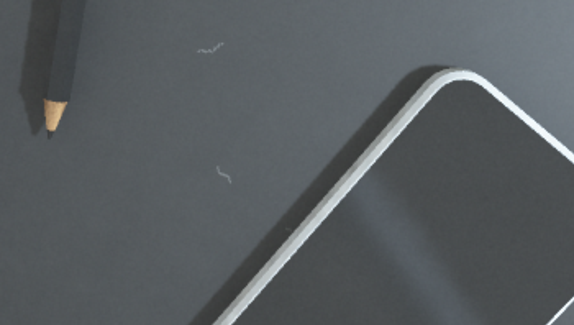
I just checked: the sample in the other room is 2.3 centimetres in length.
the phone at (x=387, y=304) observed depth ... 24.9 centimetres
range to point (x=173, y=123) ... 23.5 centimetres
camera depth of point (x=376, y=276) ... 24.6 centimetres
